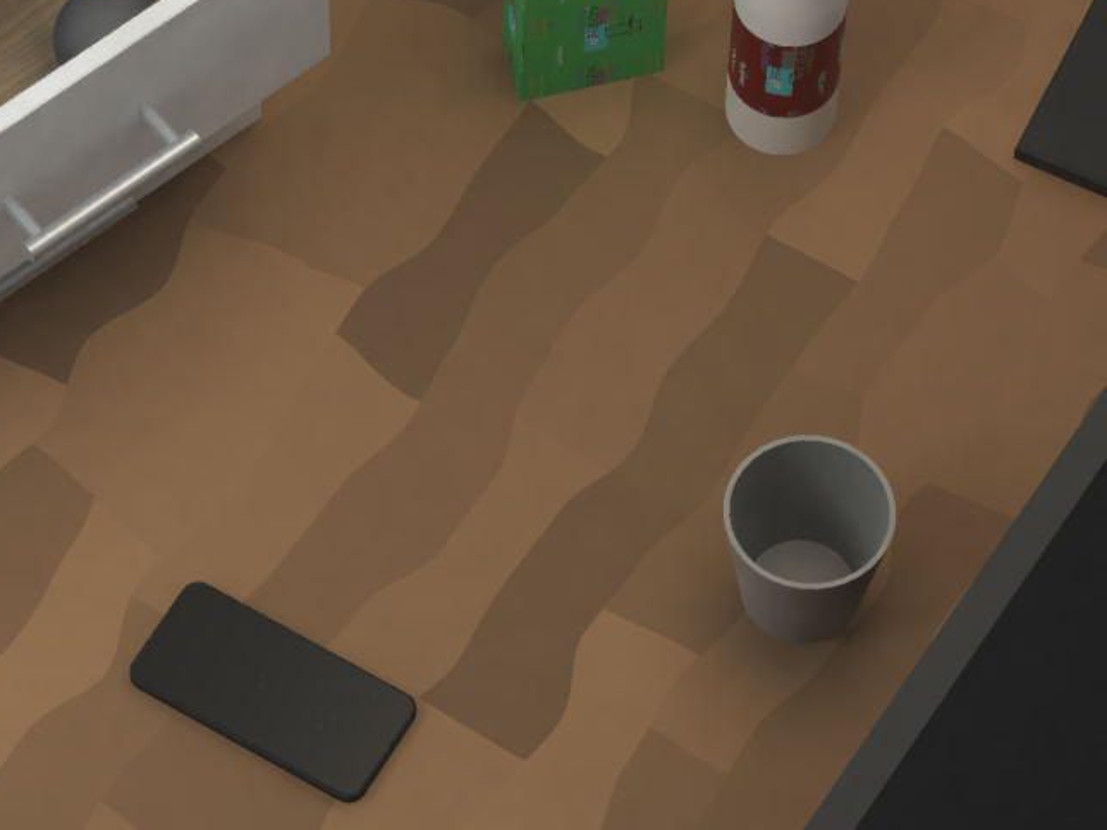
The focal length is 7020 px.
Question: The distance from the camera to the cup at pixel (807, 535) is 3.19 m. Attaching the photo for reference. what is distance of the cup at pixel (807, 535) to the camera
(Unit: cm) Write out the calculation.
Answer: Distance = 319.0 cm, as given
So the depth is 319.0 cm.
